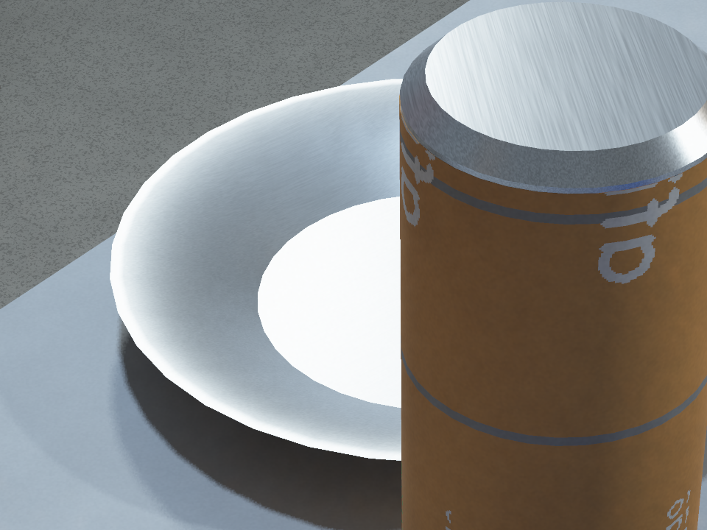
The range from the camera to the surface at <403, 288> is 389 millimeters.
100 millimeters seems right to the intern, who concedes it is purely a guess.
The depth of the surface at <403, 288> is 389 millimeters.
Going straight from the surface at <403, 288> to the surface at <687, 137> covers 58 millimeters.
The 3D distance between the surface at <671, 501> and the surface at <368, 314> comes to 149 millimeters.
